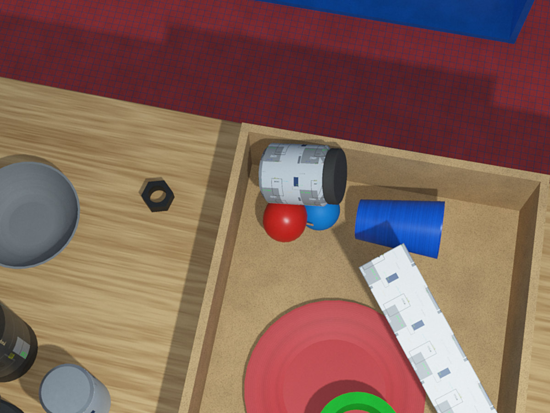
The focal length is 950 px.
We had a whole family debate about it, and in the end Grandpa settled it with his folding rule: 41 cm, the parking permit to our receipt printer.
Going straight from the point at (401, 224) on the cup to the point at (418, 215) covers 2.4 cm.
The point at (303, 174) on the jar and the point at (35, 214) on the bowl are 40.2 cm apart.
